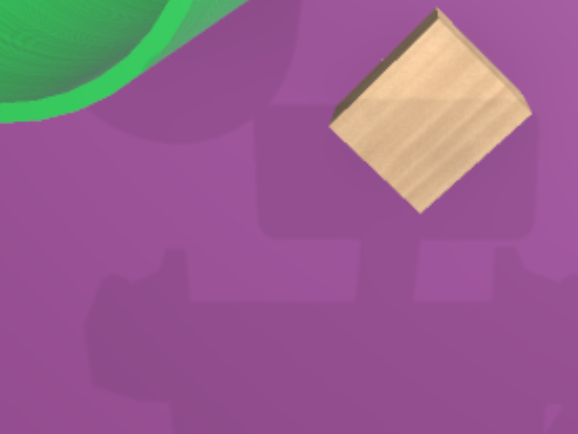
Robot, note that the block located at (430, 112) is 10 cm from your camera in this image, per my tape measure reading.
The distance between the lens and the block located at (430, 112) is 10 cm.
